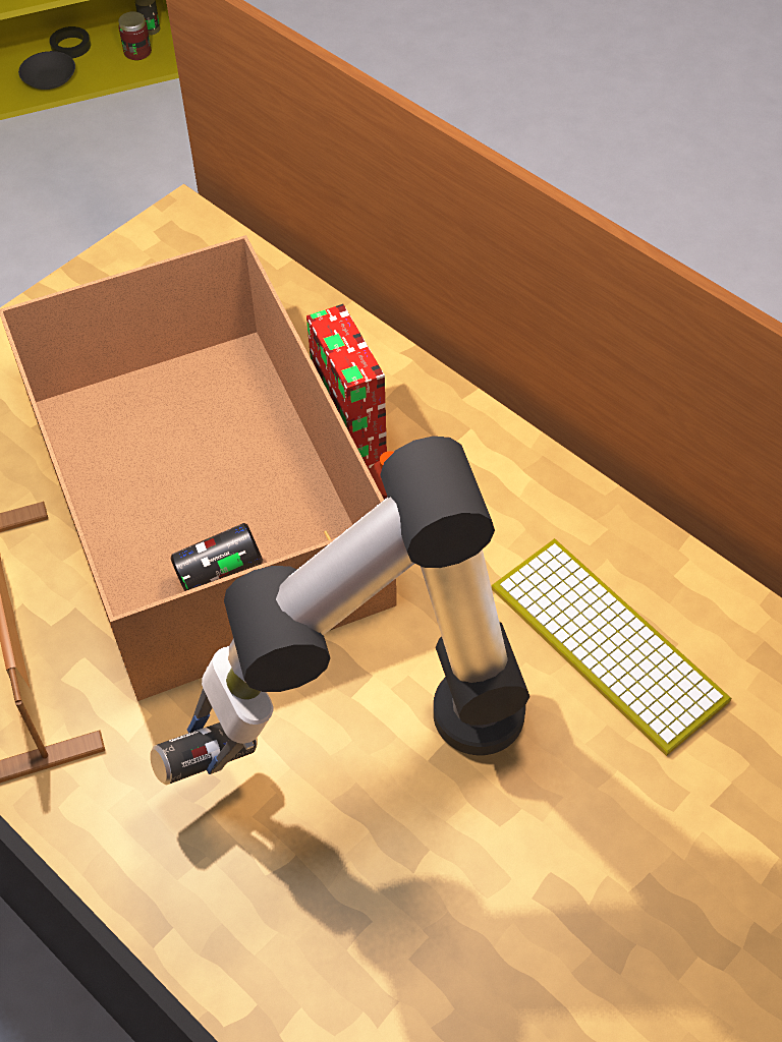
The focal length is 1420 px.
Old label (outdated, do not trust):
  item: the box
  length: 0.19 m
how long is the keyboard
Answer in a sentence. Along its longest axis, the keyboard measures 0.36 m.
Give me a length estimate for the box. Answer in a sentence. The span of the box along its longest direction is 0.22 m.
